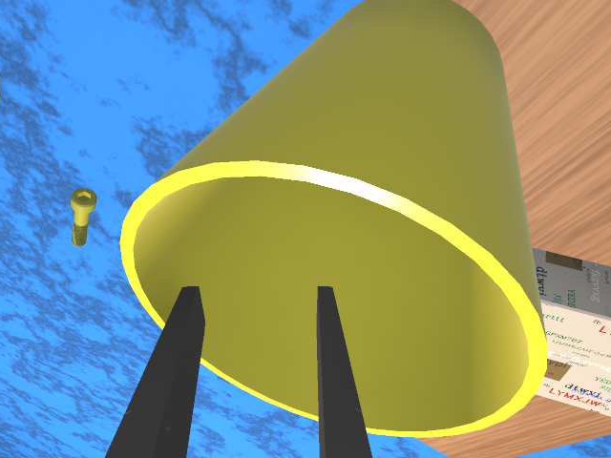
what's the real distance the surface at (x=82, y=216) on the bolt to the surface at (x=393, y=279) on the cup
Estimated: 19.4 cm.
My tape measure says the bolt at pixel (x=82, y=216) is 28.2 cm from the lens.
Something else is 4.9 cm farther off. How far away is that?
That comes to 33.1 cm.
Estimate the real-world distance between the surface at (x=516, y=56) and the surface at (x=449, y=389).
I get 10.2 cm.
